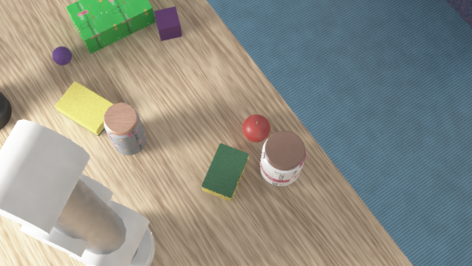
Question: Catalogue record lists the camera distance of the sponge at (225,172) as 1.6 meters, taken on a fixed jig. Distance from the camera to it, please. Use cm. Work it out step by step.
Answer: Distance = 160.0 cm (from the question)
There's nothing to calculate: the depth is 160.0 cm.
